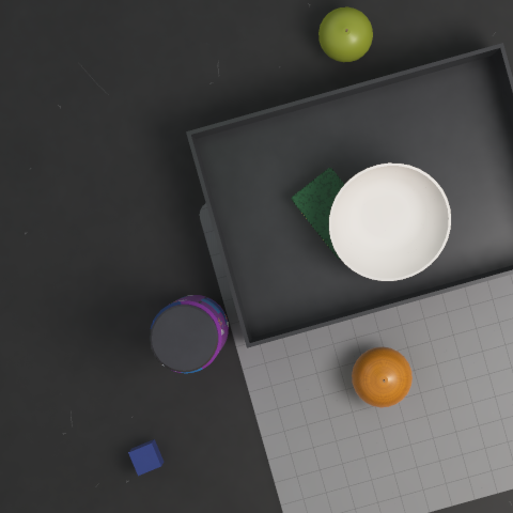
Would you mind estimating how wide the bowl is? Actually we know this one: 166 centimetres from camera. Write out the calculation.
Distance ≈ 166.0 cm (given)
Edge pixels: (329, 222), (450, 222)
Size in the image = 450 - 329 = 121 px
Focal length ≈ 1300 px
Real size = distance · size in the image / focal length = 166.0 · 121 / 1300 = 15.5 cm
